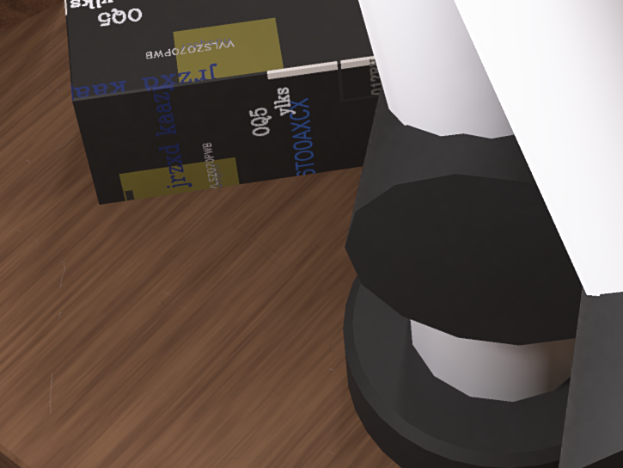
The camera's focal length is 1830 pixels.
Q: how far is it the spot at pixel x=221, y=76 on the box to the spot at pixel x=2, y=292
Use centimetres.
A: 13.4 cm
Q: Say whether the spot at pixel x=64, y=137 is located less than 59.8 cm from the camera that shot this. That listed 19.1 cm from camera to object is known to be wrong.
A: no
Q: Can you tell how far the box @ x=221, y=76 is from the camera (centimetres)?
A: 74.9 cm.
